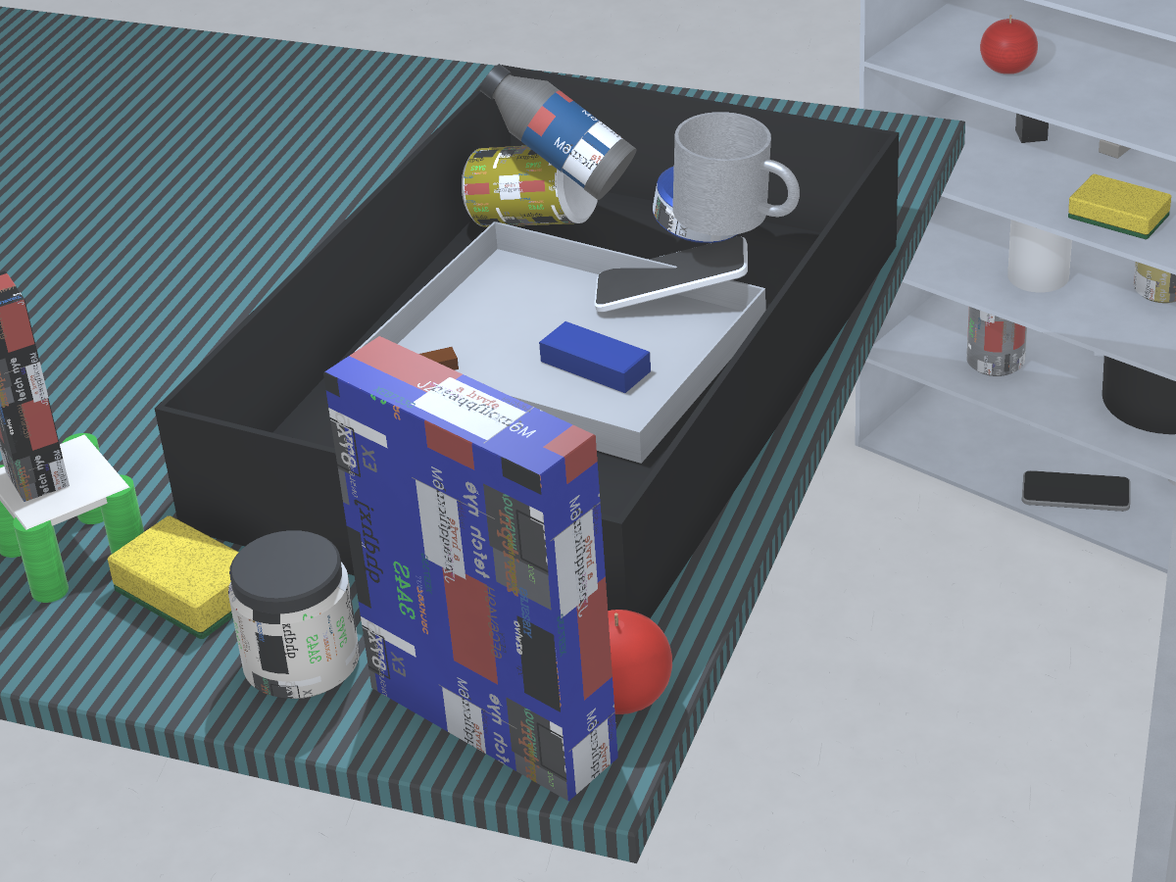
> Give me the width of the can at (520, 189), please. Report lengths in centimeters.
7 cm.
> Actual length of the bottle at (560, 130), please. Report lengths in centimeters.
15 cm.
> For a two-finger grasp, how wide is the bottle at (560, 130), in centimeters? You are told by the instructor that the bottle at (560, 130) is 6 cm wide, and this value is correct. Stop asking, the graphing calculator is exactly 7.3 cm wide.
6 cm.
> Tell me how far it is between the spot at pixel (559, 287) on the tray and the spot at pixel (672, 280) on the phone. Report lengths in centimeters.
12 cm.
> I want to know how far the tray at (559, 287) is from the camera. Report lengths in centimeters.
227 cm.
